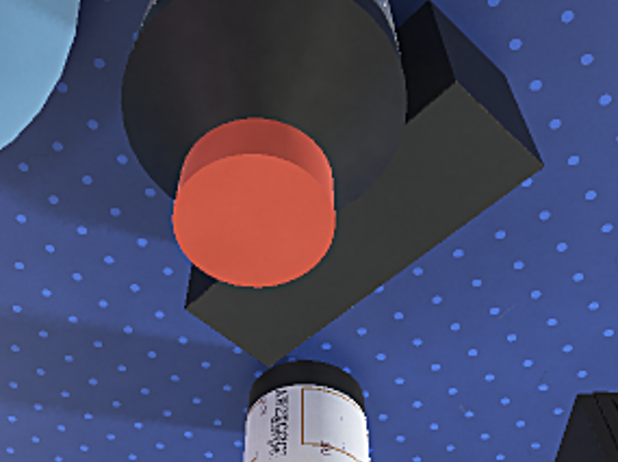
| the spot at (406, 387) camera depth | 38.1 centimetres |
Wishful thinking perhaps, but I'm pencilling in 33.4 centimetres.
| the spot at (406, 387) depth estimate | 38.1 centimetres |
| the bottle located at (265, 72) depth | 16.3 centimetres |
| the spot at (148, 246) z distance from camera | 33.4 centimetres |
